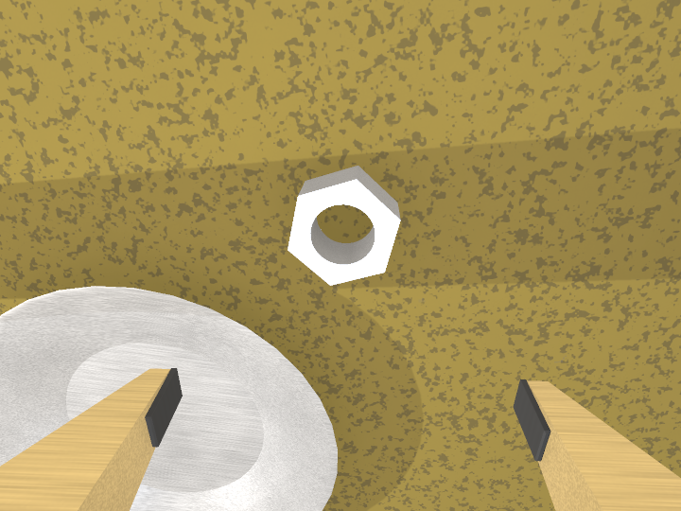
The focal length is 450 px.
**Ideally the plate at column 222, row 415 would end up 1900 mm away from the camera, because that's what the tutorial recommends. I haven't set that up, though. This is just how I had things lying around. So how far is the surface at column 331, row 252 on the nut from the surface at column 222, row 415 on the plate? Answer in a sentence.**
A straight line from the surface at column 331, row 252 on the nut to the surface at column 222, row 415 on the plate would be 116 mm long.

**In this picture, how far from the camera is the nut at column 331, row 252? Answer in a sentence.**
The nut at column 331, row 252 sits 180 mm from the camera.

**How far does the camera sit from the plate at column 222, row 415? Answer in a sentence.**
The distance from the camera to the plate at column 222, row 415 is 232 mm.

